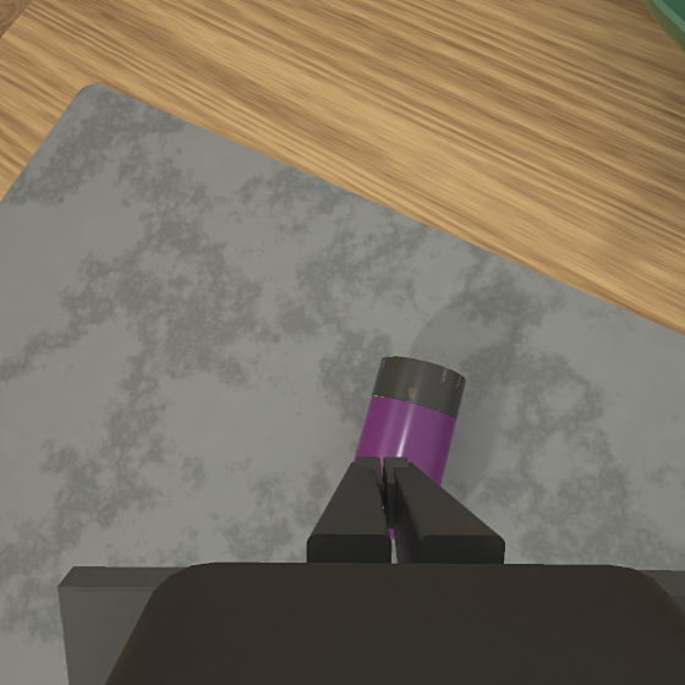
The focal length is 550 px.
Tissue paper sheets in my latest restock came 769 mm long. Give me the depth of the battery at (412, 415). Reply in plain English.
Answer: Roughly 190 mm.
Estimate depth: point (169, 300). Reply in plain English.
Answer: Looks like 255 mm.
